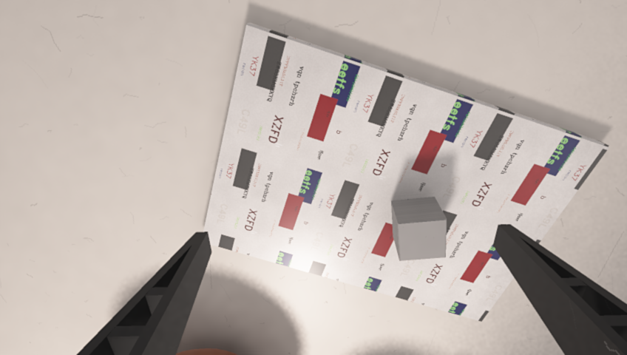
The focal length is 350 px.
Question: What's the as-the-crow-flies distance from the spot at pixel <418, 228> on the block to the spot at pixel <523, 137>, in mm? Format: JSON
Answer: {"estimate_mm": 84}

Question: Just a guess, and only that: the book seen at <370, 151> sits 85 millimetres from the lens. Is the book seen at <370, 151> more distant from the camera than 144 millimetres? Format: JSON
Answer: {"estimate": true}

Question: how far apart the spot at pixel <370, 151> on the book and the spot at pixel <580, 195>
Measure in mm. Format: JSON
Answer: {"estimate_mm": 147}

